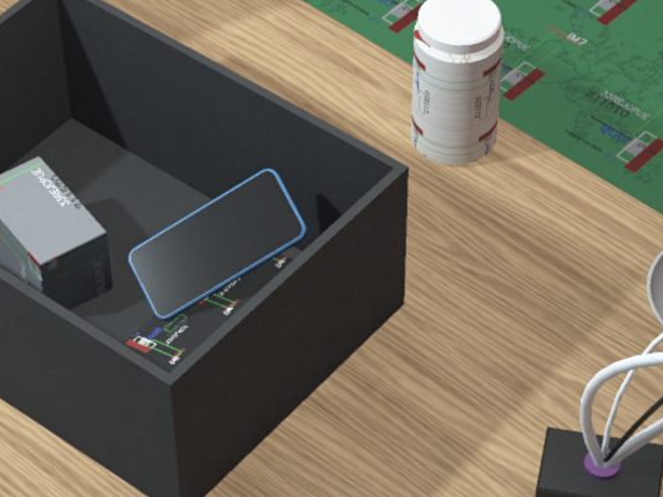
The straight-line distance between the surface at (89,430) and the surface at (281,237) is 0.8ft.
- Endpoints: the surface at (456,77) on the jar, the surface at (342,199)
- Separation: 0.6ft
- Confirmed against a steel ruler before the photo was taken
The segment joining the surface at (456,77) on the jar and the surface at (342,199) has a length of 0.6ft.
